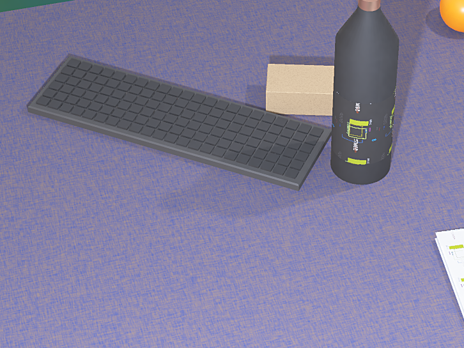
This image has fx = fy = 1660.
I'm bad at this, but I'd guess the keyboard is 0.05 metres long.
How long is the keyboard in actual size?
0.43 metres.
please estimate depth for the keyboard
2.45 metres.
